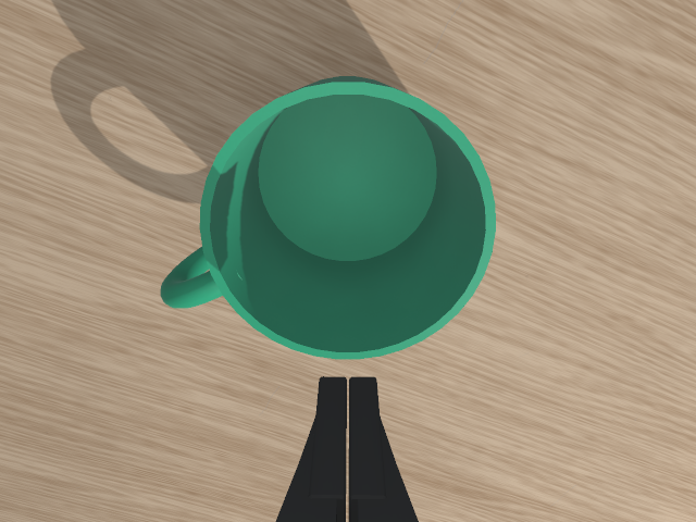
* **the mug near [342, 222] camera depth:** 0.202 metres
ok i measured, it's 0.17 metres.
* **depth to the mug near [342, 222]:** 0.17 metres
